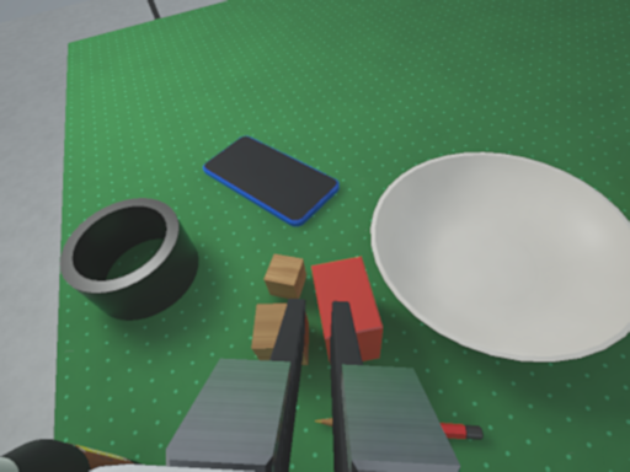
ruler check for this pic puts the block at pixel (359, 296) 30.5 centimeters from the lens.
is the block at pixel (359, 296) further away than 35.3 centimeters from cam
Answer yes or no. no
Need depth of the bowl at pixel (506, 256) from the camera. approx. 39 centimeters
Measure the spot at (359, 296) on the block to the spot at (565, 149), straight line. approx. 38.5 centimeters
